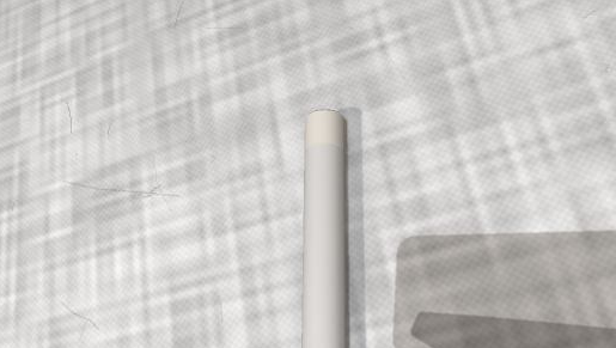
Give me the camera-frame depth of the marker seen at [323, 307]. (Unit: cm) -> 20.8
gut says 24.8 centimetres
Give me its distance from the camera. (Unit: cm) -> 20.8
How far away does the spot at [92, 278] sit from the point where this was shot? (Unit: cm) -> 25.7
